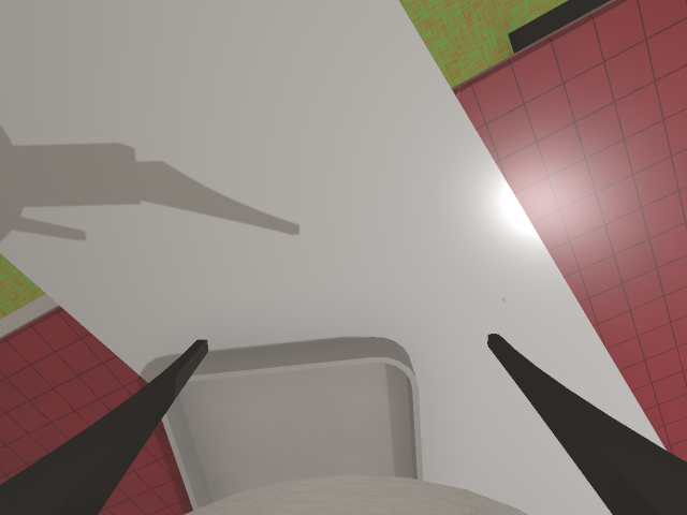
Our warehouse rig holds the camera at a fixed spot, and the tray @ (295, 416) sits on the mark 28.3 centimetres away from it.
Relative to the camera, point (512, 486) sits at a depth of 31.6 centimetres.
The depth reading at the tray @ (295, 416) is 28.3 centimetres.
